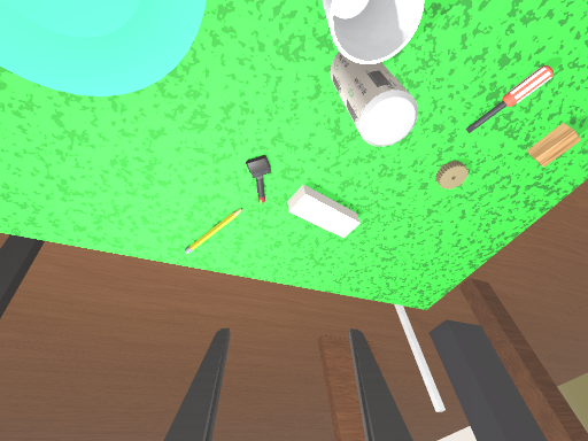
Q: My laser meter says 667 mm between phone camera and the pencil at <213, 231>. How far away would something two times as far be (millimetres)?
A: 1334 mm
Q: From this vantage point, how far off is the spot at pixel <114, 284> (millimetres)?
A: 2139 mm
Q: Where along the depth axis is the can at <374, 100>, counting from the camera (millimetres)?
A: 352 mm
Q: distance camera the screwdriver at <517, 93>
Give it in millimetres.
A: 530 mm
